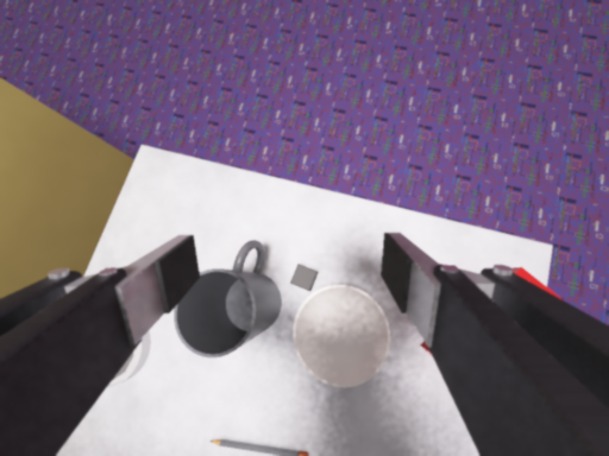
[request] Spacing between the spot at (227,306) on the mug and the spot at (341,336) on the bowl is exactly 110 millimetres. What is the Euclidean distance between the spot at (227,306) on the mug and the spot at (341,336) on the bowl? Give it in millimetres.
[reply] 110 millimetres
